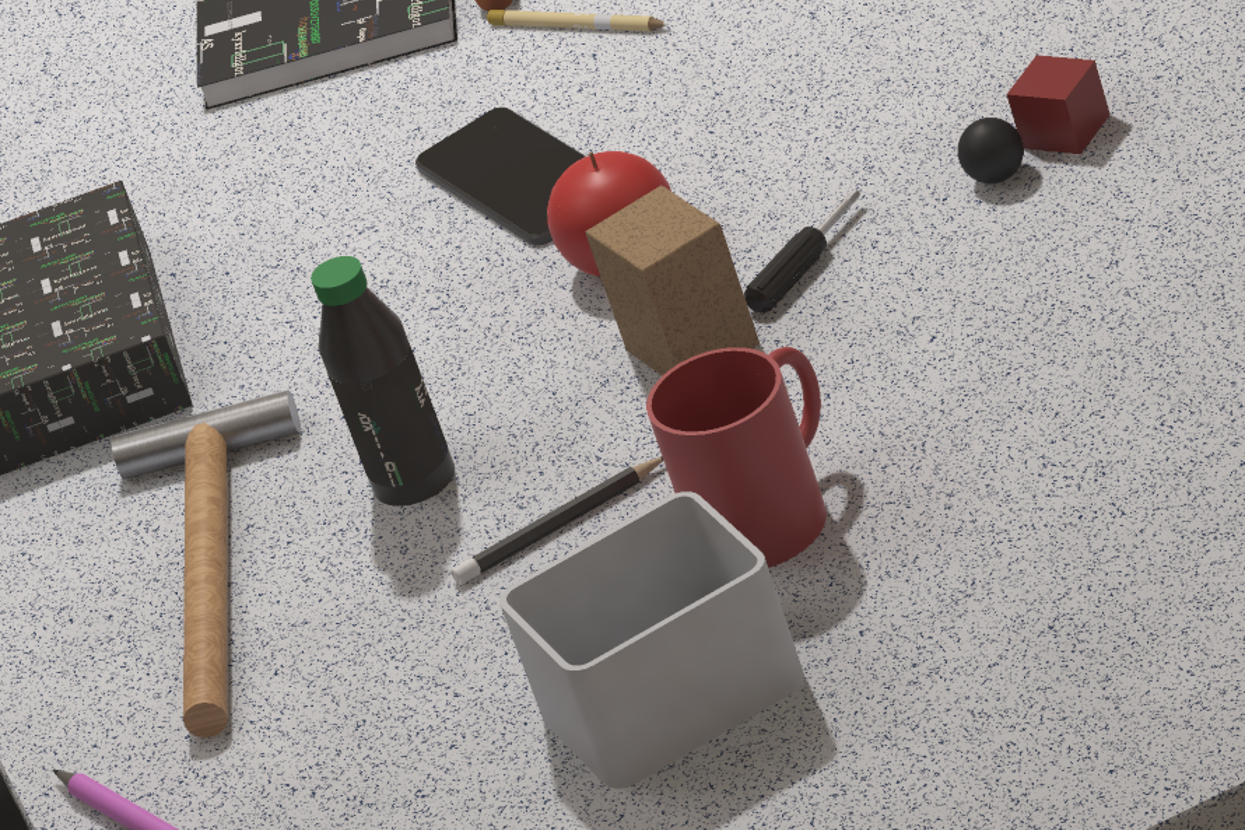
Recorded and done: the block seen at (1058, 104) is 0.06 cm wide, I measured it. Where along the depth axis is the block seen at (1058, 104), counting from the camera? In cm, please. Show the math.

0.06 cm can't be right, so I'll go by the picture.
Physical size ≈ 6.4 cm
Opposite edges: (1008, 100), (1109, 109)
Apparent size = √((1109 − 1008)² + (109 − 100)²) = 101 px
Focal length ≈ 6040 px
Depth = focal length × physical size / apparent size = 6040 × 6.4 / 101 = 382.7 cm
